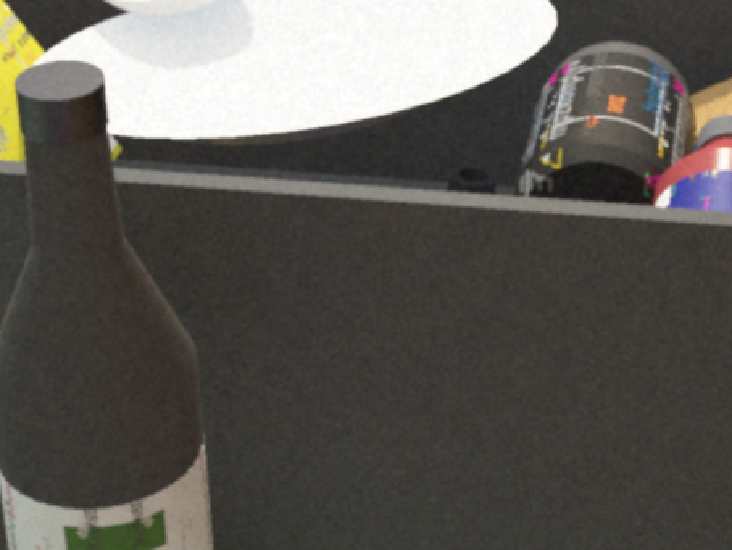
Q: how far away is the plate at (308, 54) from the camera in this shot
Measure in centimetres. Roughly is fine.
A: About 105 cm.
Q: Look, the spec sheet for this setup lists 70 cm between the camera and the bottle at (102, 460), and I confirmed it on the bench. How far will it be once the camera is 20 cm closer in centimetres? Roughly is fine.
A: It works out to 50 cm.
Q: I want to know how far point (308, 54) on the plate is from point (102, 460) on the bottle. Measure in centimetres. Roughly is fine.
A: I get 34 cm.
